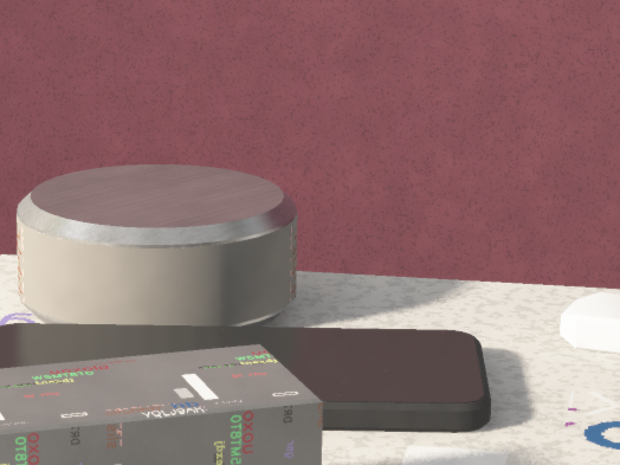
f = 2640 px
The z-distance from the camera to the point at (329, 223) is 133.6 inches.
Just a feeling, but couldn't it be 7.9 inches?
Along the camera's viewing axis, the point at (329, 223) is 133.6 inches out.
